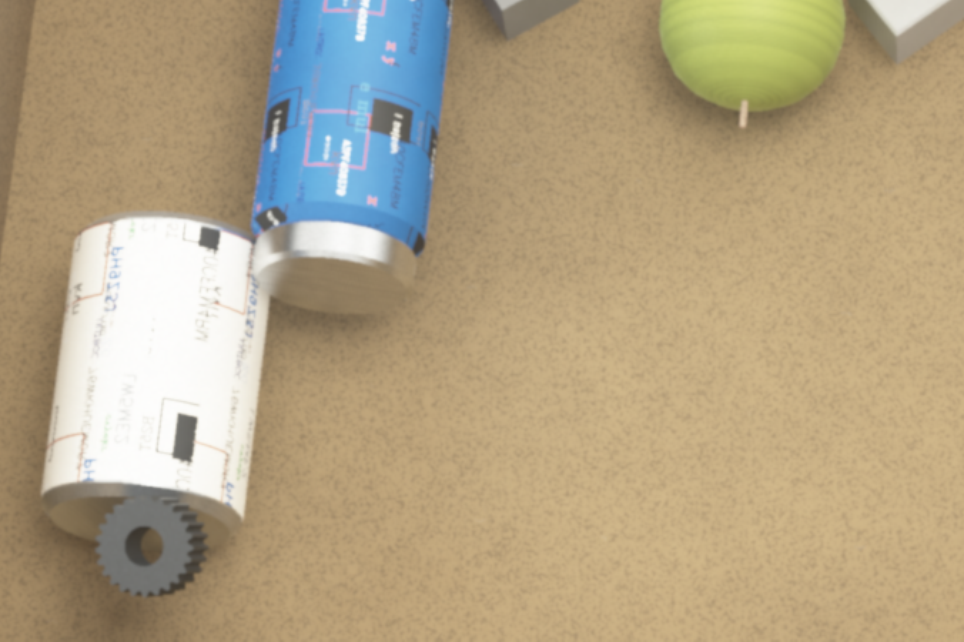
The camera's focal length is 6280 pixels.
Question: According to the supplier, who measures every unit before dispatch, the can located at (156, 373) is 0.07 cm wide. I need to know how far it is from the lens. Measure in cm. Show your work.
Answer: 0.07 cm can't be right, so I'll go by the picture.
True size ≈ 7.3 cm
Edges: (59, 367), (257, 391)
Size in pixels = √((257 − 59)² + (391 − 367)²) = 199 px
Distance = focal length × true size ÷ size in pixels = 6280 × 7.3 ÷ 199 = 230.4 cm
